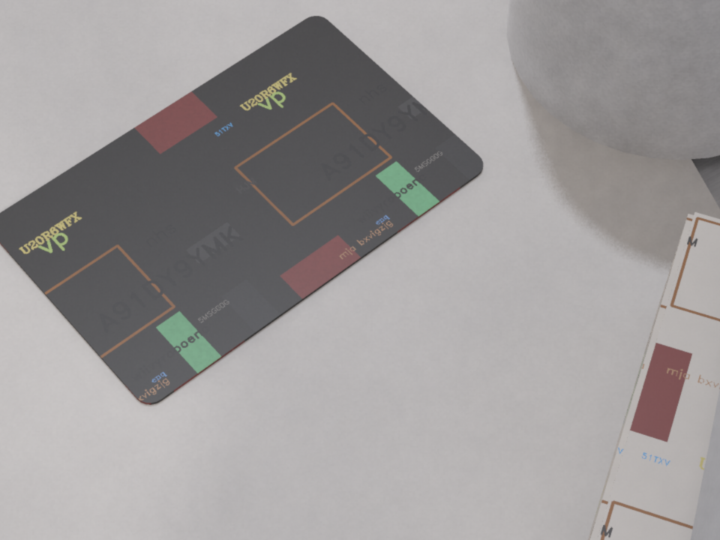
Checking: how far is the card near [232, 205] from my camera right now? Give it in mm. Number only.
323

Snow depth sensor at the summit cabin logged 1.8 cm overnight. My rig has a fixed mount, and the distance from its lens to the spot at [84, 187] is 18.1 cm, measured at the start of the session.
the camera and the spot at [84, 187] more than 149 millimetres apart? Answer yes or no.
Yes.

